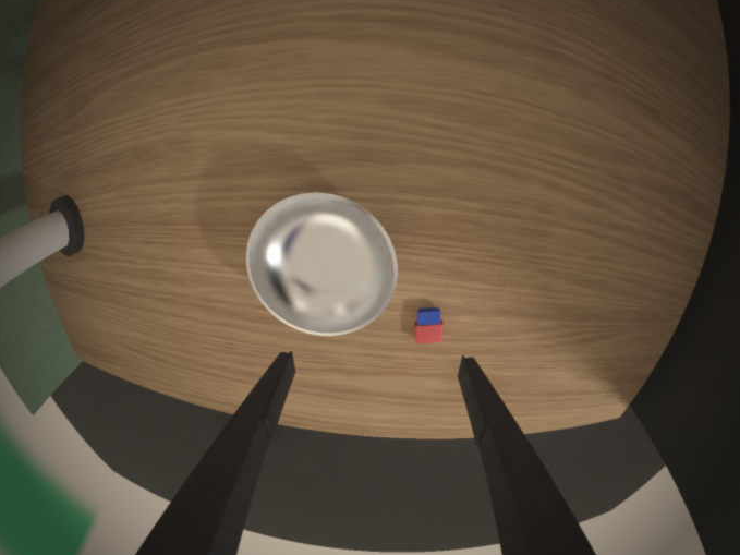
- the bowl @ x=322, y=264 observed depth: 0.266 m
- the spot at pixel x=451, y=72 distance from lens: 0.19 m
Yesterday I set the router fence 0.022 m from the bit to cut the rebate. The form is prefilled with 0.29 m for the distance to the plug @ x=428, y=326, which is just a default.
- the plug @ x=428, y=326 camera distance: 0.281 m
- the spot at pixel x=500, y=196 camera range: 0.232 m
